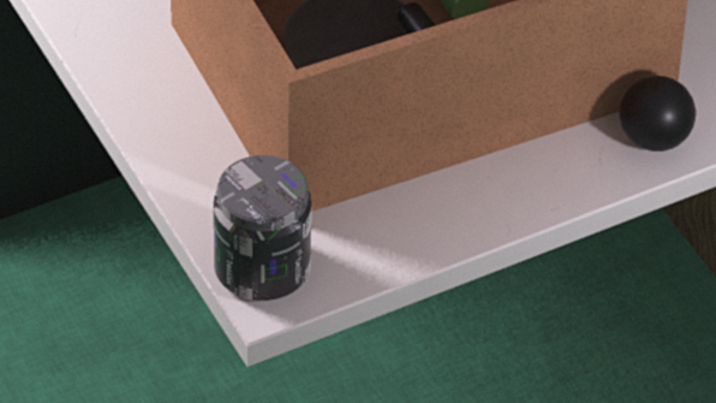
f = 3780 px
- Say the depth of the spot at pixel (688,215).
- 4.15 m
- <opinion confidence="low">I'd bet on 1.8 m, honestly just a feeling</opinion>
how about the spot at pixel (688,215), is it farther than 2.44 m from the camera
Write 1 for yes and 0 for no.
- 1
